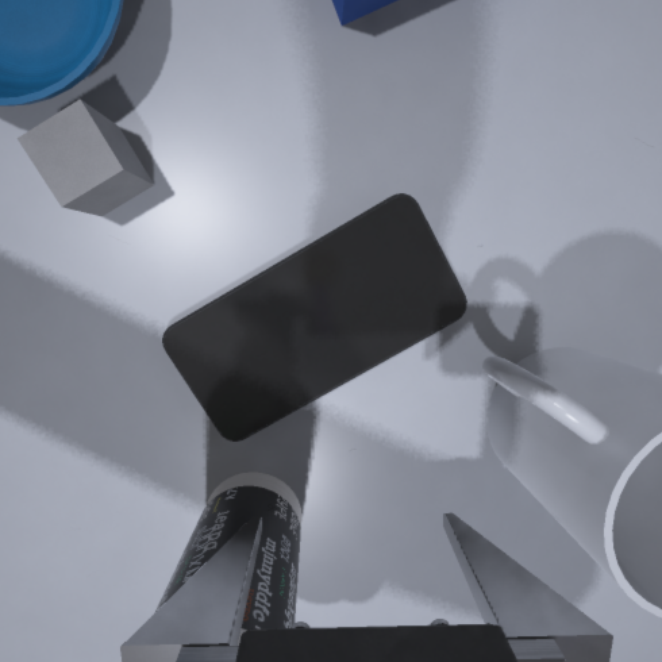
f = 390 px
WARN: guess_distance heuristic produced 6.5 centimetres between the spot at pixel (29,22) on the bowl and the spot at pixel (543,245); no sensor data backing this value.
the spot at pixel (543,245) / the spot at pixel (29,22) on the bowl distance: 28.8 centimetres.
